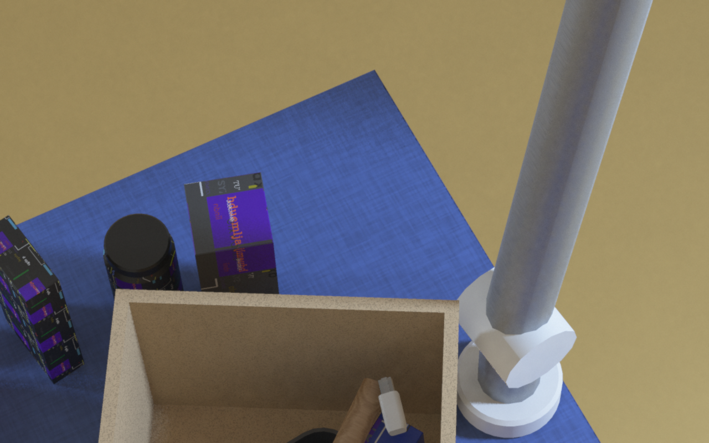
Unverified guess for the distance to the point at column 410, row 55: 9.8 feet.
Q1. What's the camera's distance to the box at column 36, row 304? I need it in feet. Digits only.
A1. 6.4

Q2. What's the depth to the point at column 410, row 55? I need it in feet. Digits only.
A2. 10.7

